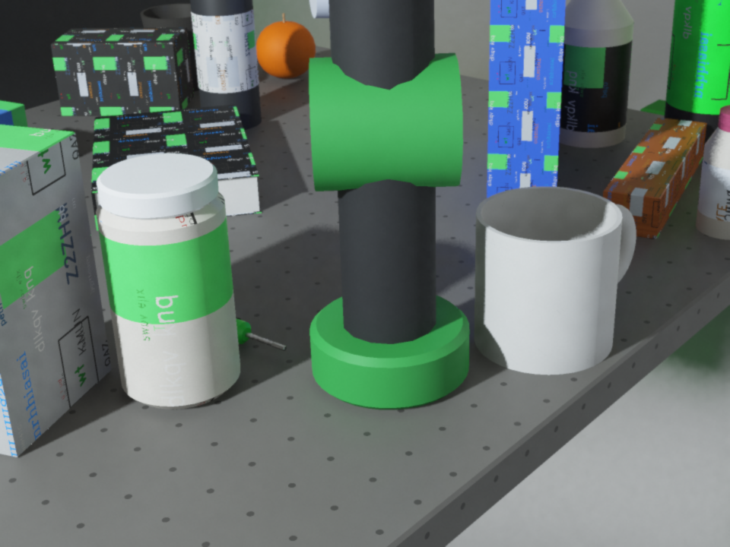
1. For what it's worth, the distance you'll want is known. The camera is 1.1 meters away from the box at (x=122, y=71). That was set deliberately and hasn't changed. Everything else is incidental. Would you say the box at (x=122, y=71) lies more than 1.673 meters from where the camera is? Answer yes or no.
No.
